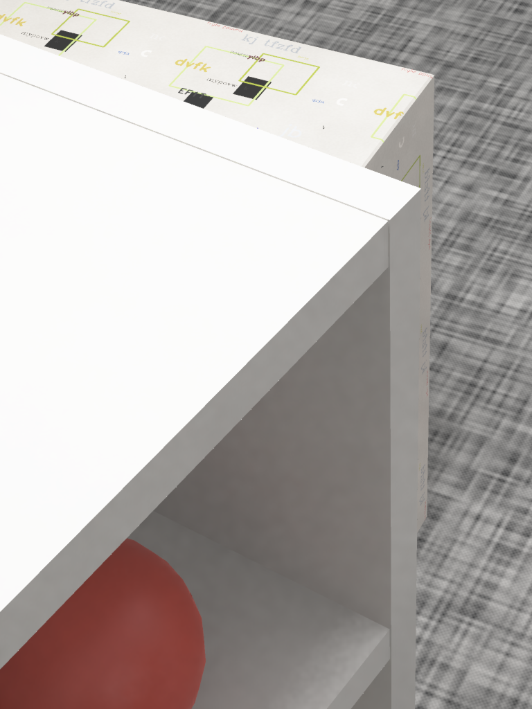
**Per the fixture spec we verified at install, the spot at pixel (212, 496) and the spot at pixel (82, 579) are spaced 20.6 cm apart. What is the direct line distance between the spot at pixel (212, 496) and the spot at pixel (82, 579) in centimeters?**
20.6 cm

